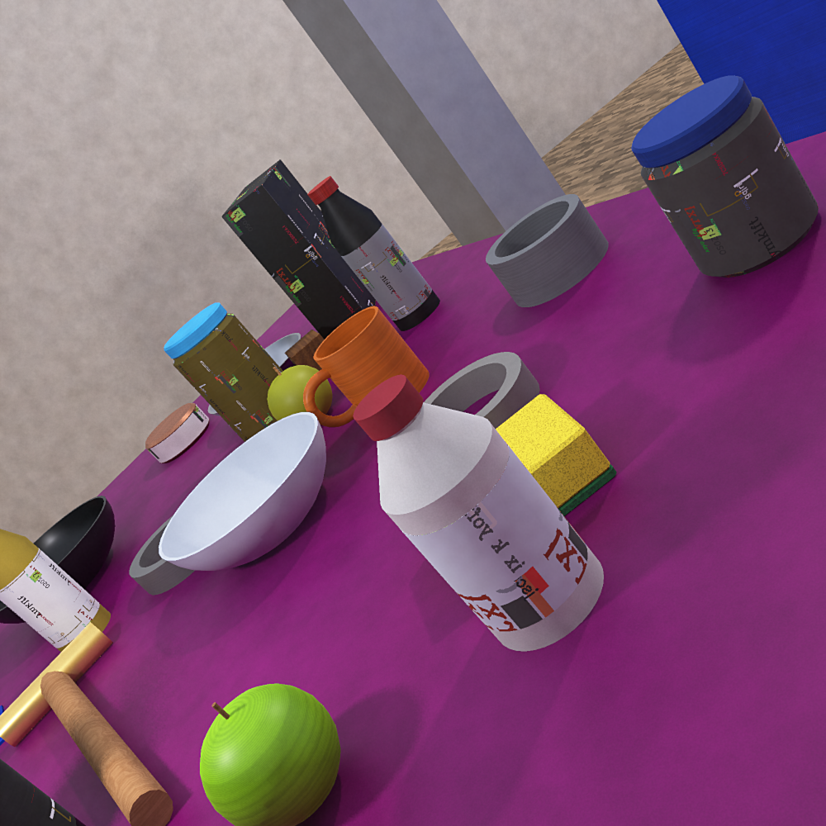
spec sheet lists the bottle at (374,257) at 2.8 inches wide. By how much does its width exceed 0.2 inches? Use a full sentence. Going by the figure you gave, it's 2.6 inches.
